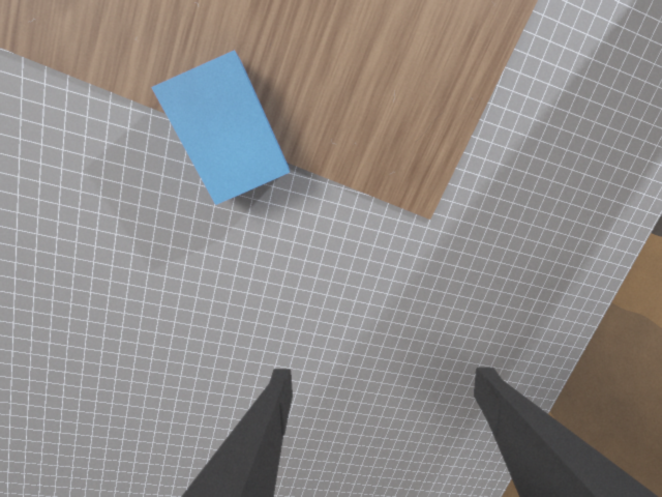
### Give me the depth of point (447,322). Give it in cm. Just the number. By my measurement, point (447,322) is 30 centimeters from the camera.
30

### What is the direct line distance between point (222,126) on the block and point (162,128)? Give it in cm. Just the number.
5.2

